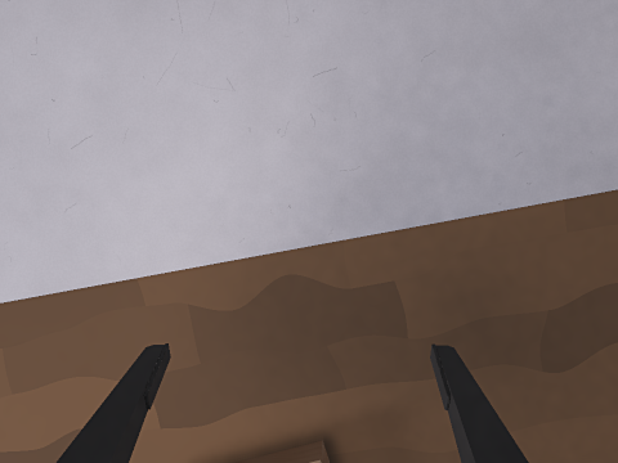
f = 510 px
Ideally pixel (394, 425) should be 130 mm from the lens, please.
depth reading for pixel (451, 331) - 212 mm.
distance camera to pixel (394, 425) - 219 mm.
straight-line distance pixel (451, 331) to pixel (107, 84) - 177 mm.
